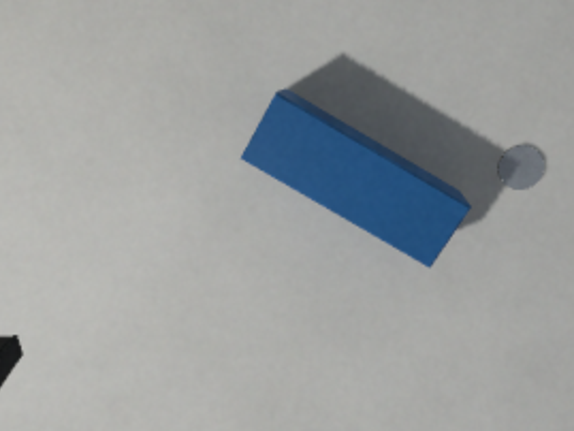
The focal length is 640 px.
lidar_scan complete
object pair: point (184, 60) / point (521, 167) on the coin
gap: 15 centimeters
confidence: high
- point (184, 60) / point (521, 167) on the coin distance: 15 centimeters.
